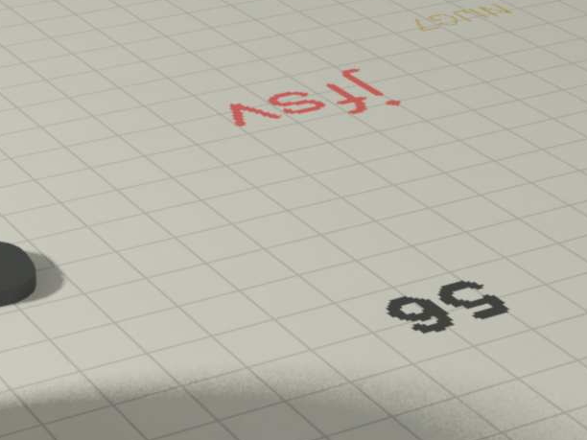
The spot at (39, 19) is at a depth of 46cm.
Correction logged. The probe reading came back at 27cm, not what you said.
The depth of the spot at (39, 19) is 27cm.
